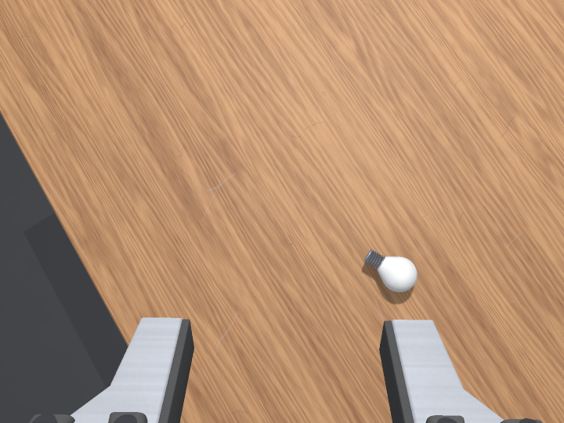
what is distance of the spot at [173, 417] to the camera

roughly 10 cm

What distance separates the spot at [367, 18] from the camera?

roughly 41.9 cm

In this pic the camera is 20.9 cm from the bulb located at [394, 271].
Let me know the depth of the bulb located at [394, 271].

20.9 cm

